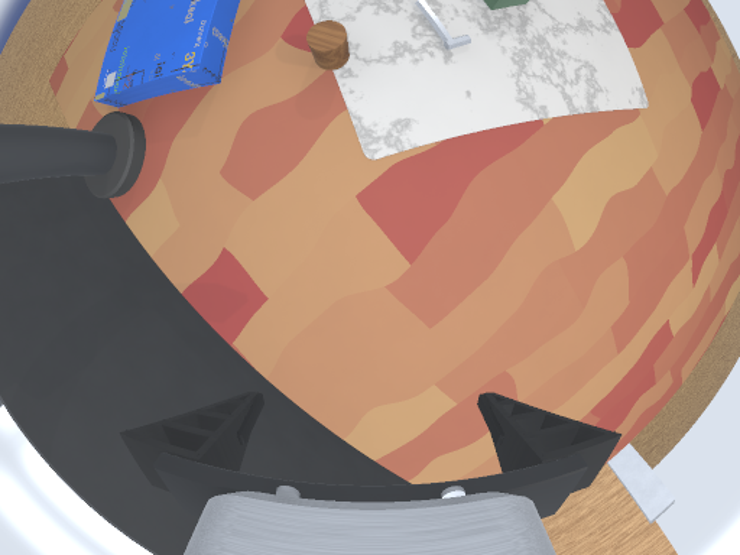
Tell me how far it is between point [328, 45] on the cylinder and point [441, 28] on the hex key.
10 cm
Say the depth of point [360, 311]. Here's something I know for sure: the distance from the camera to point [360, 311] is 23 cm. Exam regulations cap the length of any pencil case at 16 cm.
From what you told me, 23 cm.
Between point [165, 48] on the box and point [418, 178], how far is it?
Straight line: 23.1 cm.
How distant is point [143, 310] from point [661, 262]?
It comes to 67.4 cm.
